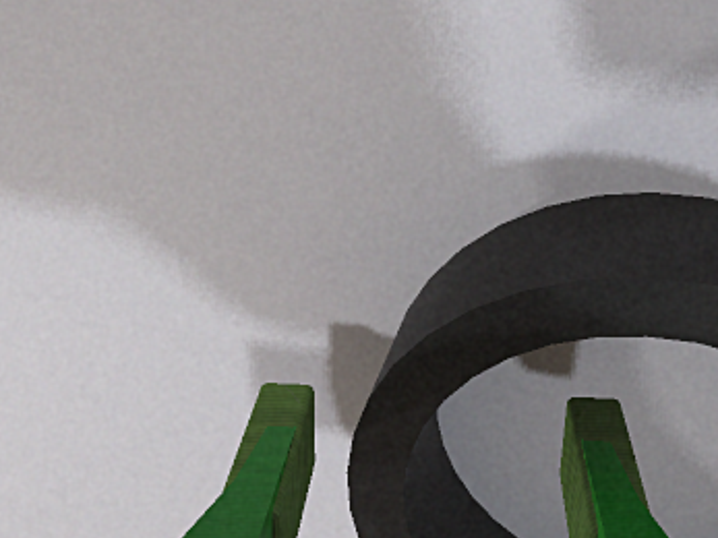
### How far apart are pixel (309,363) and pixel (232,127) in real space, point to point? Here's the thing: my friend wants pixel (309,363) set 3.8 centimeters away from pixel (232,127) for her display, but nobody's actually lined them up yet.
~4.7 centimeters

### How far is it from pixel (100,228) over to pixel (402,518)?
Approximately 7.4 centimeters.

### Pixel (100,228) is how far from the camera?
17.6 centimeters from the camera.

